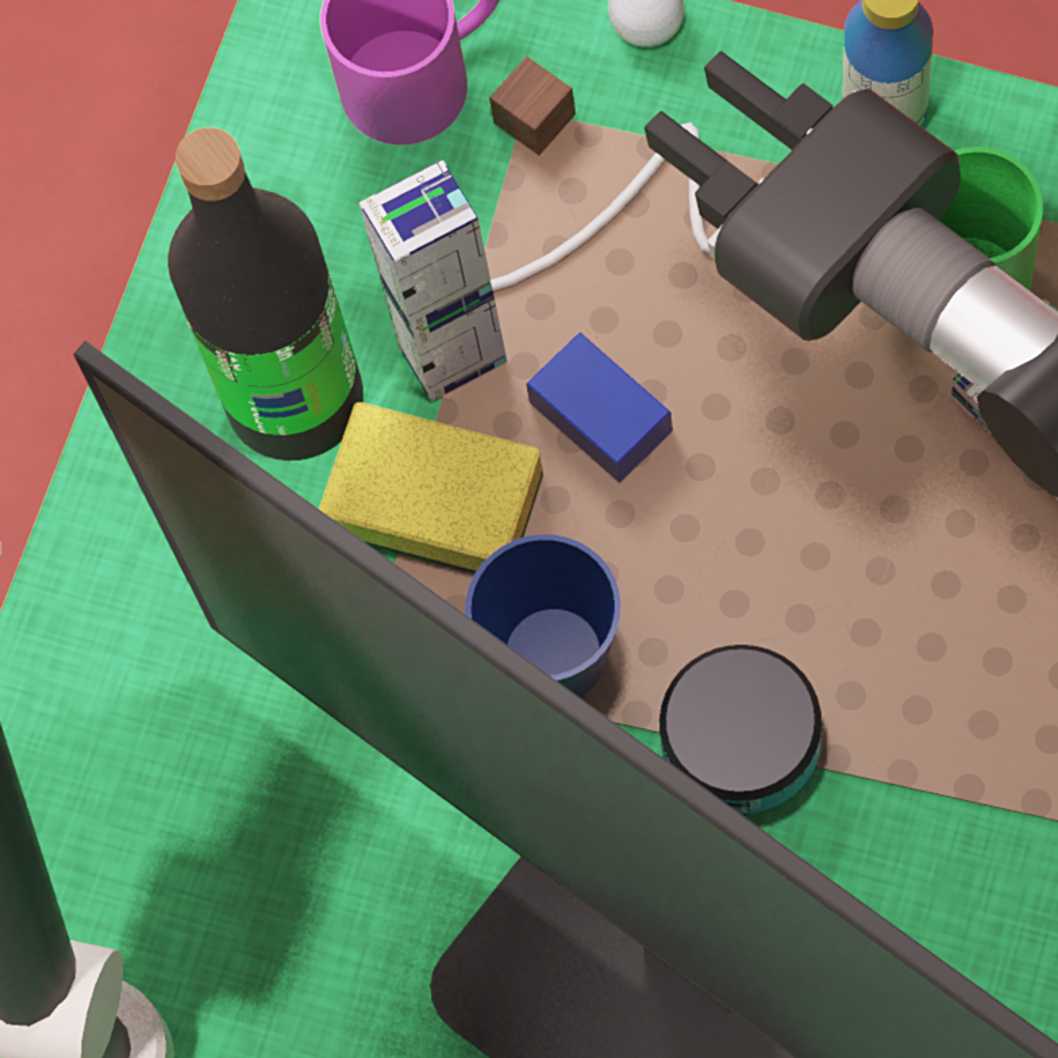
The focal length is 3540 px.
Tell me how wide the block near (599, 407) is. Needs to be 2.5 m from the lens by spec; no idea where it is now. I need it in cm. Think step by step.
Depth ~ 190.4 cm
Edge pixels: (571, 438), (628, 374)
Size in pixels = sqrt((628 - 571)**2 + (438 - 374)**2) = 86 px
Actual size = depth * size in pixels / focal length = 190.4 * 86 / 3540 = 4.6 cm
